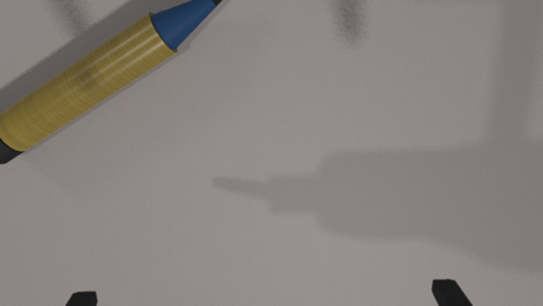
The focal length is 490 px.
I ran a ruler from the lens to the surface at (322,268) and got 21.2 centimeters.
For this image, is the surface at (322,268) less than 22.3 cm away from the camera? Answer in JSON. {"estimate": true}
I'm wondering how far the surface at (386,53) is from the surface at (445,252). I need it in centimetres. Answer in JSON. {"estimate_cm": 9.2}
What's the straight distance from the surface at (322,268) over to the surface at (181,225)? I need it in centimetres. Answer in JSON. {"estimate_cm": 6.3}
